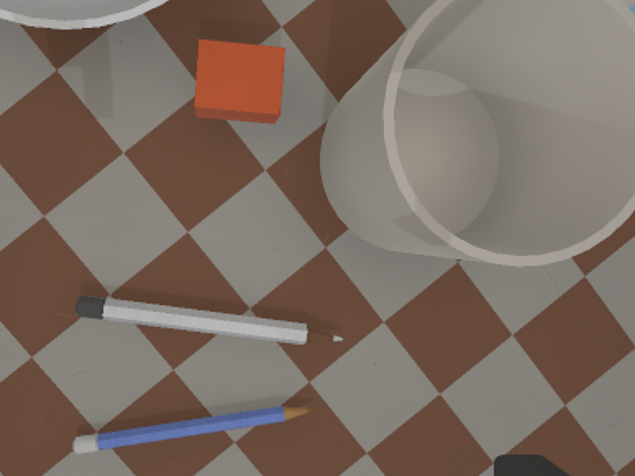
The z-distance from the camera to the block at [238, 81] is 0.182 metres.
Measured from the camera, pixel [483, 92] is 0.214 metres away.
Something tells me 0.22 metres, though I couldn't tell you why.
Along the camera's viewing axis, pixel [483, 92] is 0.214 metres out.
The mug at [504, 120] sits 0.214 metres from the camera.
